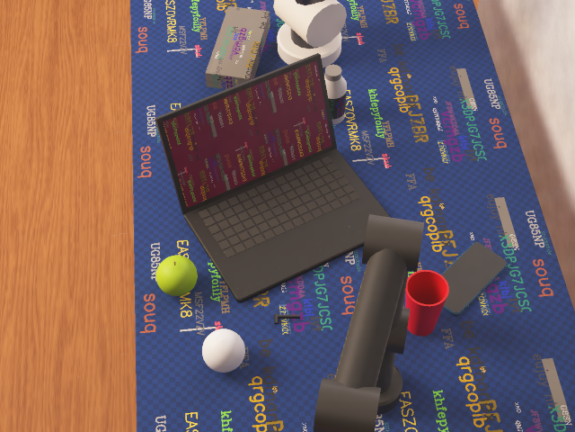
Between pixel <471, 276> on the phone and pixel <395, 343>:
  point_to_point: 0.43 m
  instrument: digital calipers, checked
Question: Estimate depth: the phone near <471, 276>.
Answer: 2.12 m.

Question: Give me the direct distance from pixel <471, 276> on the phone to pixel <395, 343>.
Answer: 0.43 m.

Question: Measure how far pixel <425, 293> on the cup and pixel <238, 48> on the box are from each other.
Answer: 0.83 m.

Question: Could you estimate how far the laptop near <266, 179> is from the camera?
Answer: 2.28 m.

